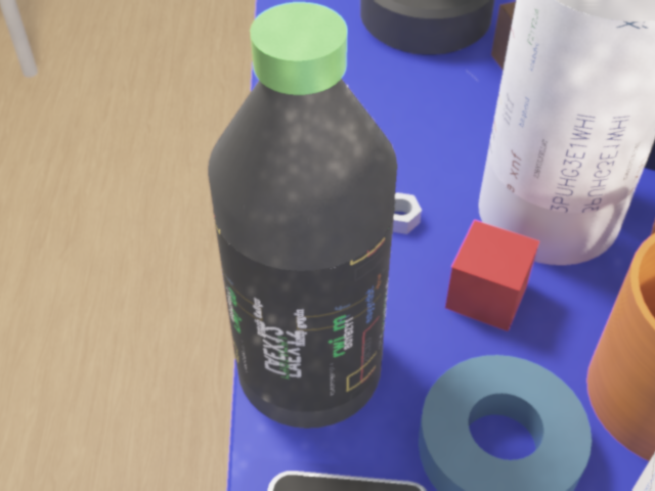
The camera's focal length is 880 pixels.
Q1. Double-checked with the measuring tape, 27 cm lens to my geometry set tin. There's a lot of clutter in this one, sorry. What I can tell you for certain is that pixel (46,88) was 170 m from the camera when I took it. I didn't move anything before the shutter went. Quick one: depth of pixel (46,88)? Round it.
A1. That 170 m doesn't fit this picture. I'd estimate 166 cm.

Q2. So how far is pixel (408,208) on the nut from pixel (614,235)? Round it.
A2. 11 cm

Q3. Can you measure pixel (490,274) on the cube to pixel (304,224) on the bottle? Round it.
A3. 15 cm

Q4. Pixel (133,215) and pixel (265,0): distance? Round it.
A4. 89 cm

